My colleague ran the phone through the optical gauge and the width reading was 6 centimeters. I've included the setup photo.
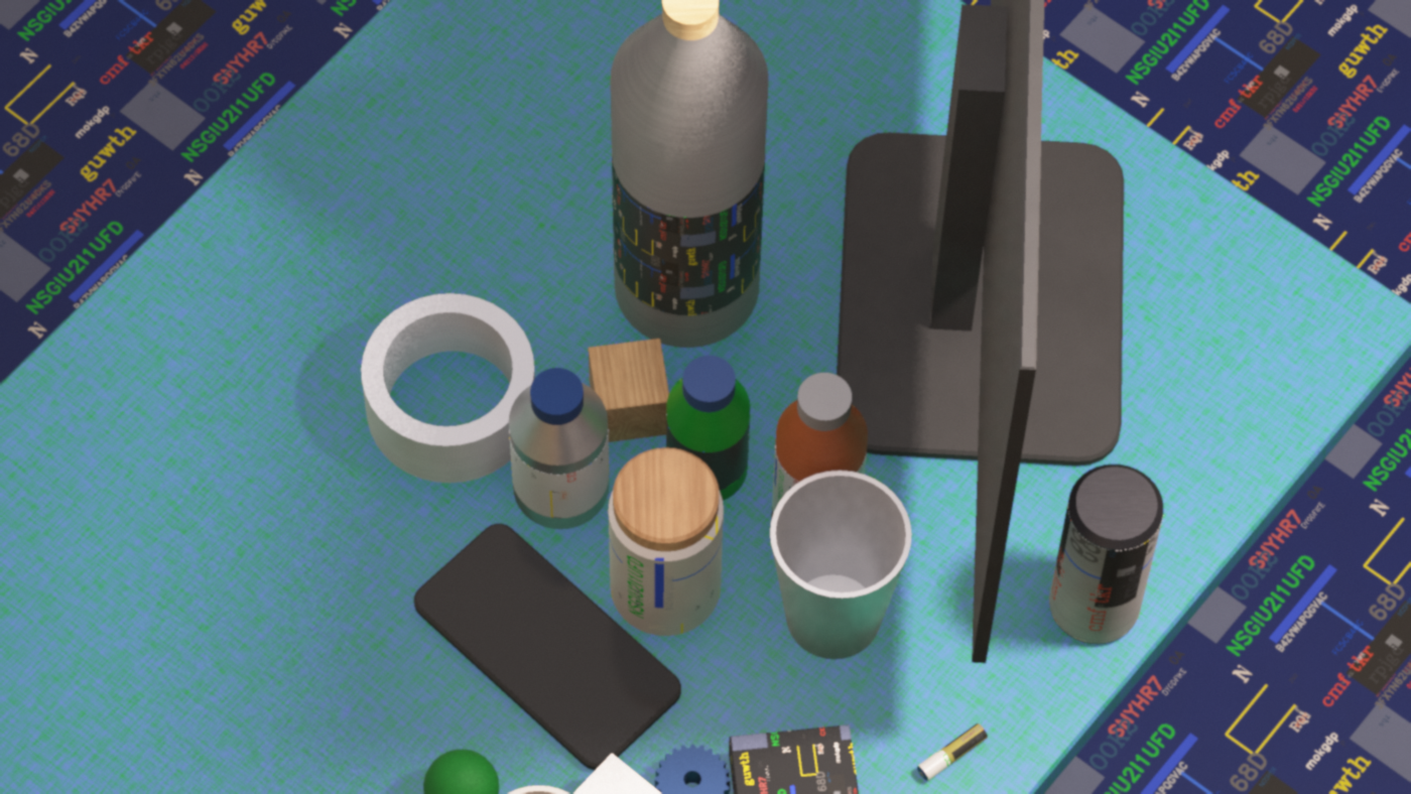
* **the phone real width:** 6 centimeters.
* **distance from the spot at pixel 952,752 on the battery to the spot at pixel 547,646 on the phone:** 19 centimeters.
